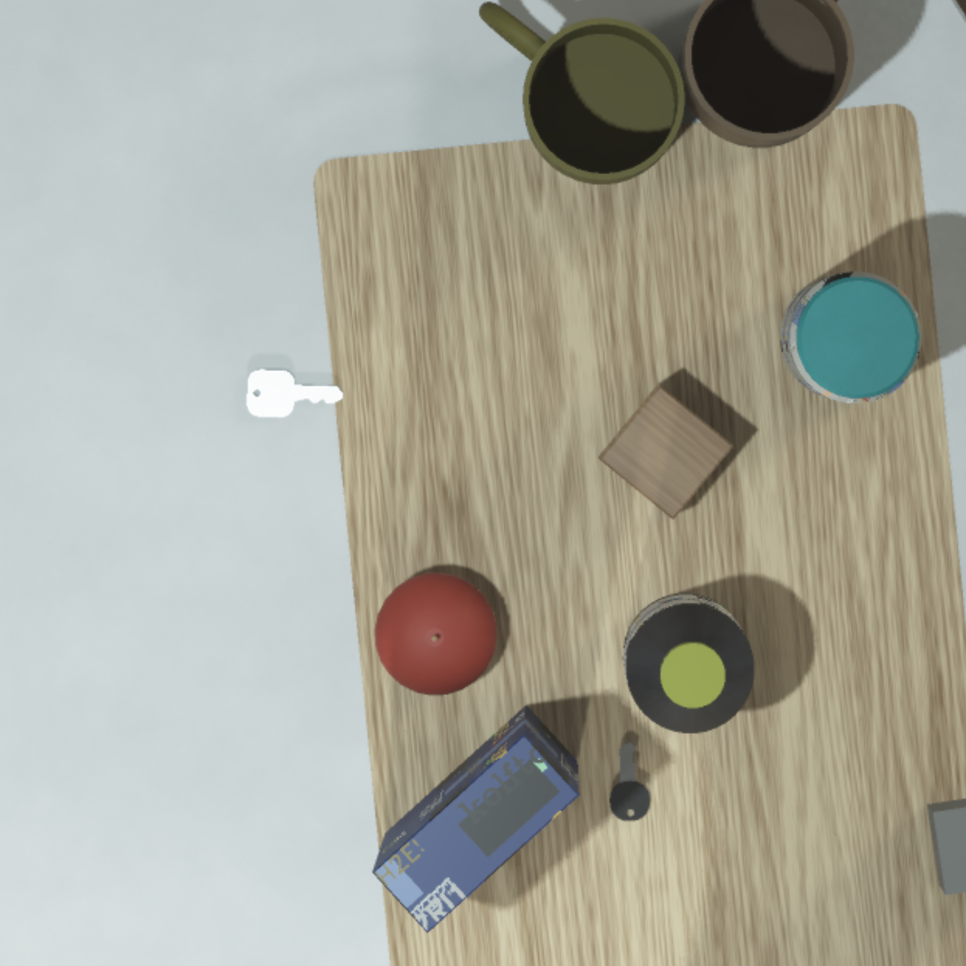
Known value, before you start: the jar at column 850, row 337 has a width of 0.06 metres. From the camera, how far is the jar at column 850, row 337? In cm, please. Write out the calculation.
Real size = 6.0 cm (your figure)
Edge pixels: (780, 337), (920, 337)
Apparent size = 920 − 780 = 140 px
Focal length ≈ 5060 px
Distance = focal length × real size / apparent size = 5060 × 6.0 / 140 = 216.9 cm
